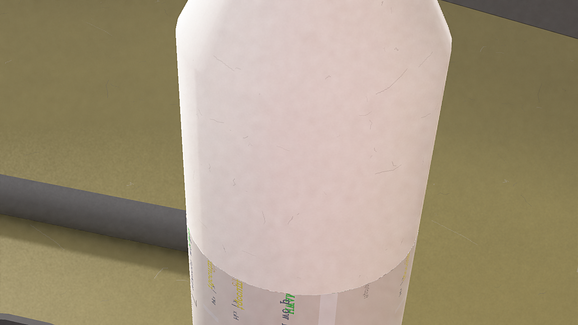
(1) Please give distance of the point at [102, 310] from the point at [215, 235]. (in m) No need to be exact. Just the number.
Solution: 0.22
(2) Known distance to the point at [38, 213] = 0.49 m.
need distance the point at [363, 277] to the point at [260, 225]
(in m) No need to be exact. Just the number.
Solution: 0.04
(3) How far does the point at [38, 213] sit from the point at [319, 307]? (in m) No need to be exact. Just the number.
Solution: 0.27
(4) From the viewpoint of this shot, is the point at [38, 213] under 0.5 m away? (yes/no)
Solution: yes
